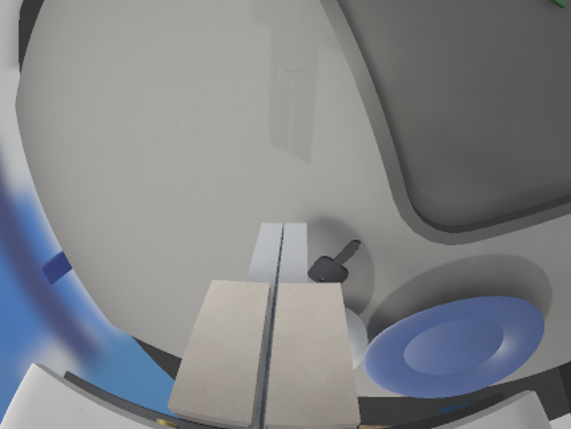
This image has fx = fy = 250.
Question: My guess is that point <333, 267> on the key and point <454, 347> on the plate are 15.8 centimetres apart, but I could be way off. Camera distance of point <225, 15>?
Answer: Roughly 11.3 centimetres.

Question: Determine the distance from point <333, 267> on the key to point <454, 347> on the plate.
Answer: It comes to 13.5 centimetres.

